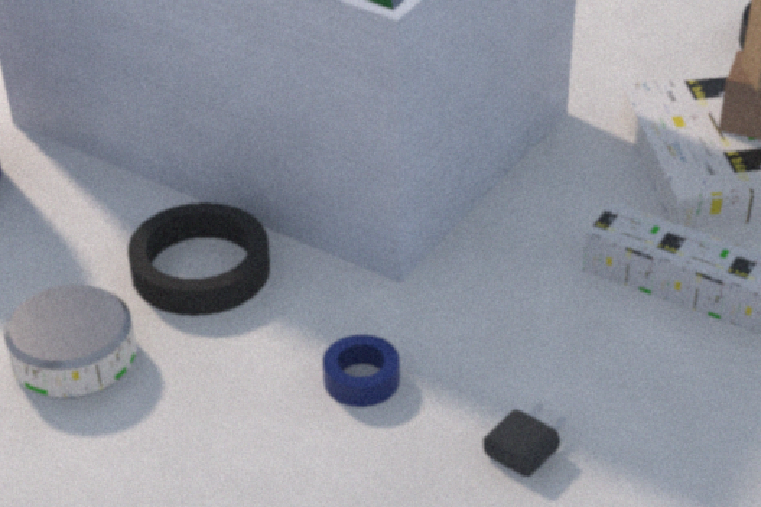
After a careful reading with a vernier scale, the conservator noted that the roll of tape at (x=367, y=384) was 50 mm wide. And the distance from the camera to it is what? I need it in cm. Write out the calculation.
True size = 5.0 cm (your figure)
Edges: (324, 370), (399, 370)
Apparent size = 399 - 324 = 75 px
Focal length ≈ 1540 px
Depth = focal length × true size / apparent size = 1540 × 5.0 / 75 = 102.7 cm
